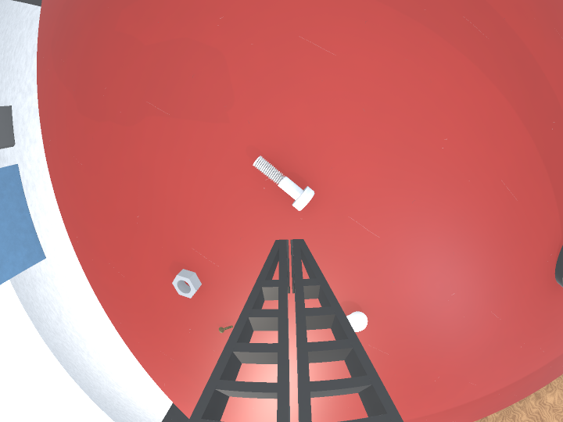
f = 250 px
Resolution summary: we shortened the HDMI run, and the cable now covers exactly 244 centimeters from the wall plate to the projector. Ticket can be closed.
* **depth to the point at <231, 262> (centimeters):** 22.9
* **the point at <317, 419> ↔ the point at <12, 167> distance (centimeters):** 243
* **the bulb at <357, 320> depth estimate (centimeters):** 20.4
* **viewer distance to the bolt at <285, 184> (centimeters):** 18.3
